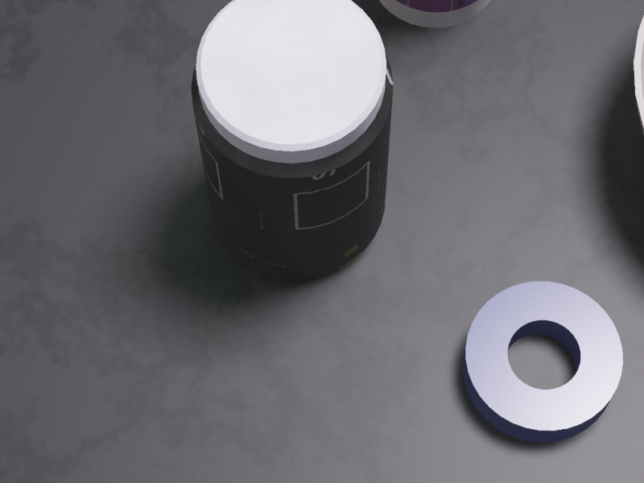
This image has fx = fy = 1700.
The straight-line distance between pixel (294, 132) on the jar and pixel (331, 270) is 13 cm.
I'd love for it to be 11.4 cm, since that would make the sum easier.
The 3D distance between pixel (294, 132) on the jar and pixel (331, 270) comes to 13 cm.
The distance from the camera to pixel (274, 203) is 69.2 cm.
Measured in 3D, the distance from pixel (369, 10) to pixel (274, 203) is 17.3 cm.
